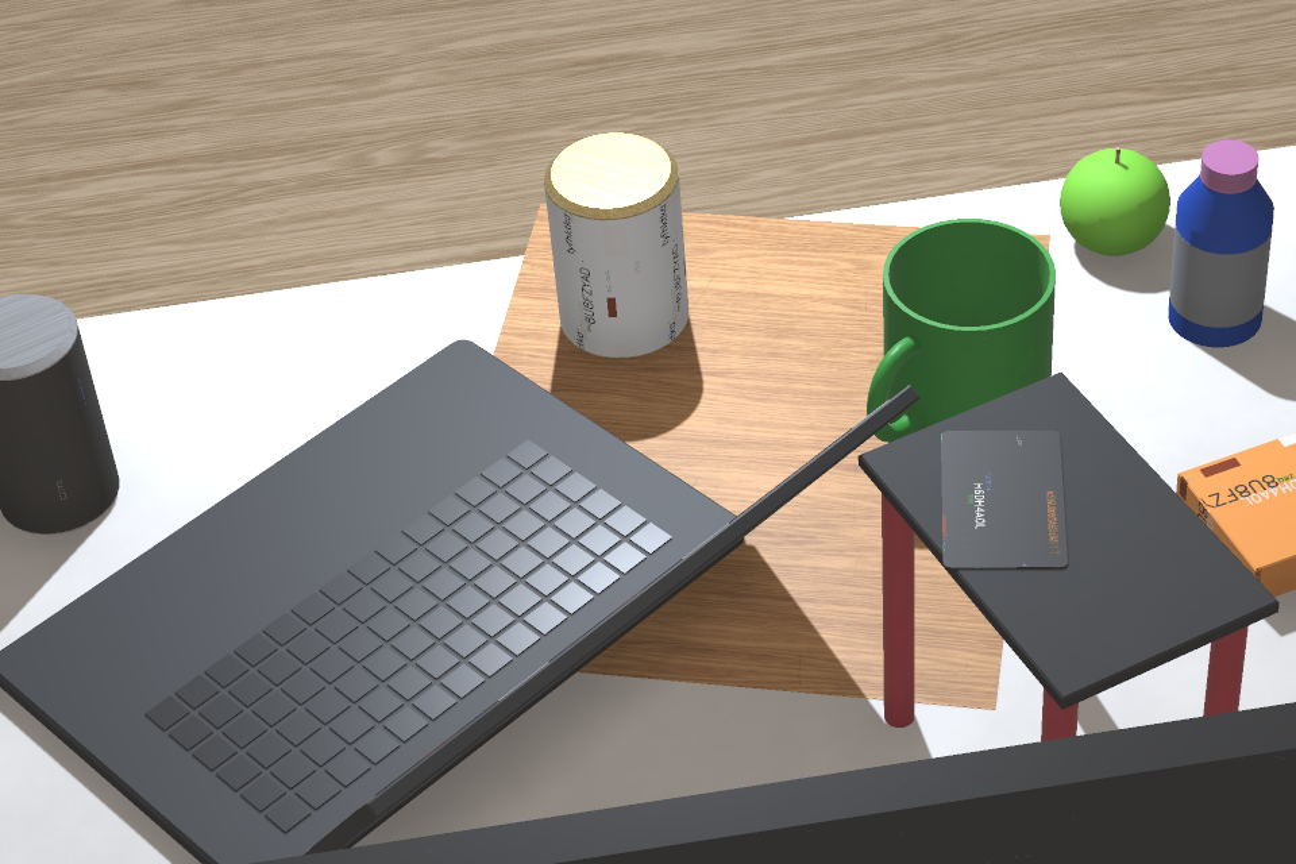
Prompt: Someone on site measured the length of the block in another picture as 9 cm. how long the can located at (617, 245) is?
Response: 13 cm

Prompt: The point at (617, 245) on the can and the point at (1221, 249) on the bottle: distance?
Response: 33 cm

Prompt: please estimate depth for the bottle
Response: 154 cm

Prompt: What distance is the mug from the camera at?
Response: 157 cm

